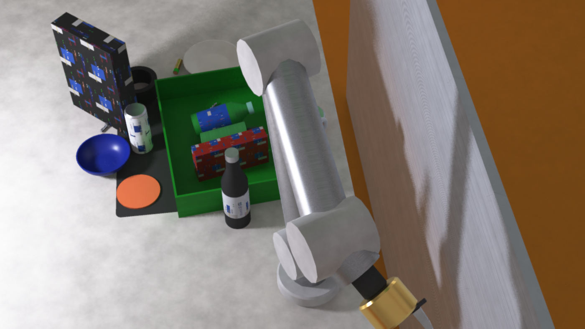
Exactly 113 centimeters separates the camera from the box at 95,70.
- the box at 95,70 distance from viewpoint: 113 centimeters
